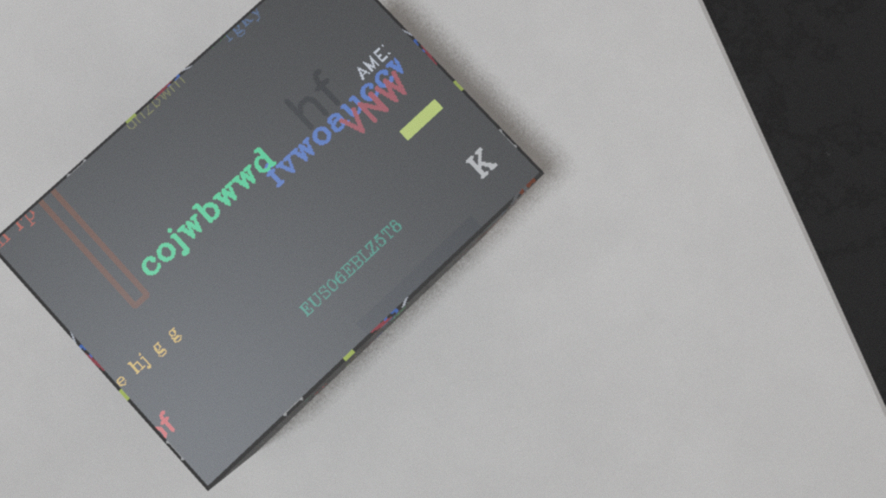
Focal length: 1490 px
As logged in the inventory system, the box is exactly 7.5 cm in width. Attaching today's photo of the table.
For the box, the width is 7.5 cm.
